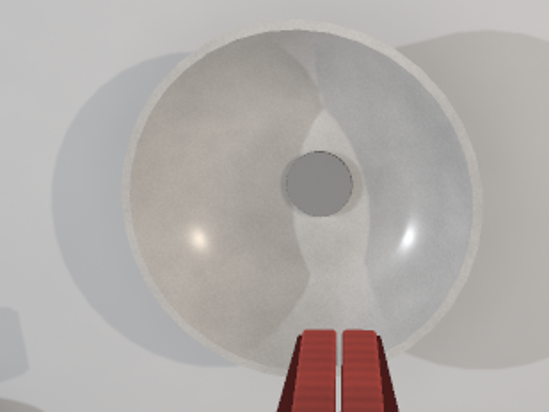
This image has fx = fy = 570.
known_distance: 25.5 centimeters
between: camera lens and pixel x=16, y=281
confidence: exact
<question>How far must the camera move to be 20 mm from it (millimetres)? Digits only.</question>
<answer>235</answer>
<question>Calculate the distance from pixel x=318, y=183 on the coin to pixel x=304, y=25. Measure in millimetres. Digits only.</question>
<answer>59</answer>
